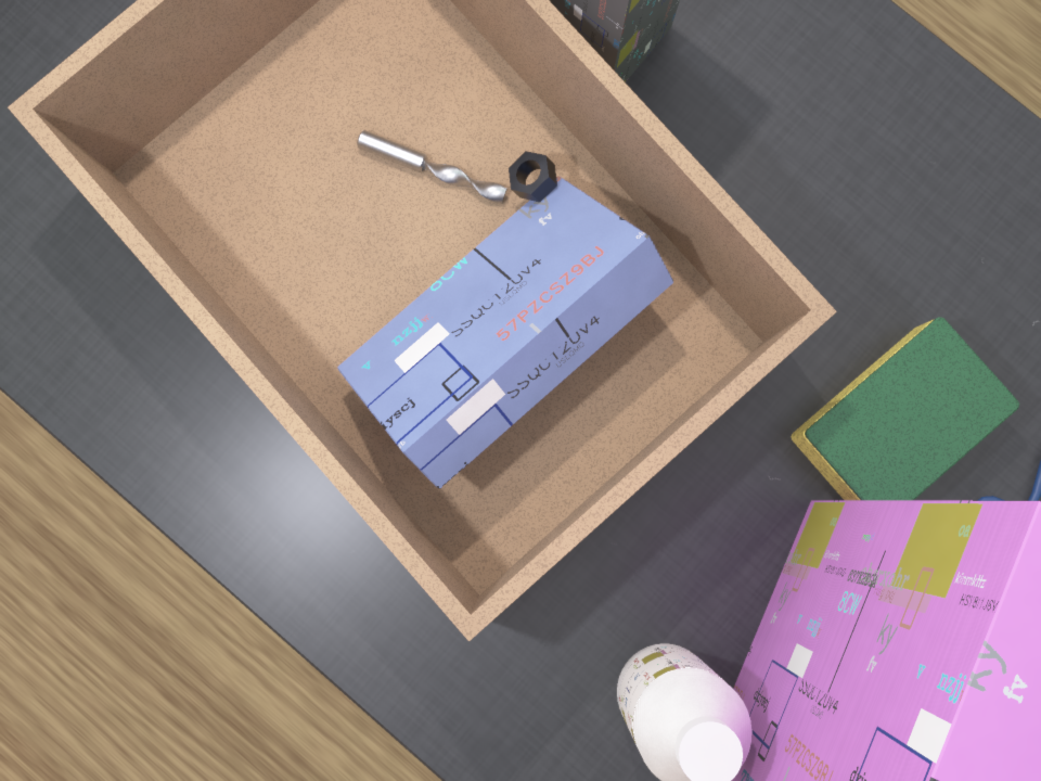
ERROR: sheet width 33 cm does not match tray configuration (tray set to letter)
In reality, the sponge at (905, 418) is 7.5 cm wide.
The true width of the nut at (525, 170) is 2.9 cm.
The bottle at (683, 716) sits 53.7 cm from the camera.
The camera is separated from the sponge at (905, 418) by 65.4 cm.
